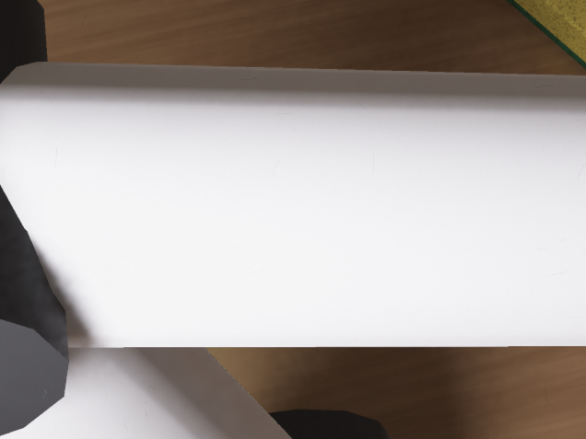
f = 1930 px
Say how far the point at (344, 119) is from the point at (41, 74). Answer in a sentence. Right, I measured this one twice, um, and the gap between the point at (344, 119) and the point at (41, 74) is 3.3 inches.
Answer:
The 3D distance between the point at (344, 119) and the point at (41, 74) comes to 3.3 inches.
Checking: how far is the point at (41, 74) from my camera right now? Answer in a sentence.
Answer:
The point at (41, 74) is at a depth of 21 inches.
